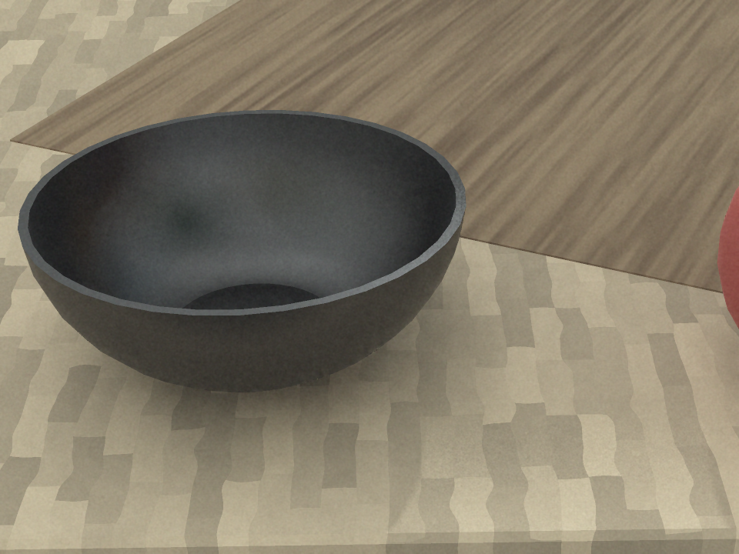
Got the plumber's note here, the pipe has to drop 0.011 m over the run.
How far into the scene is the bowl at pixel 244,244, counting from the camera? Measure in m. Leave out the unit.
0.513
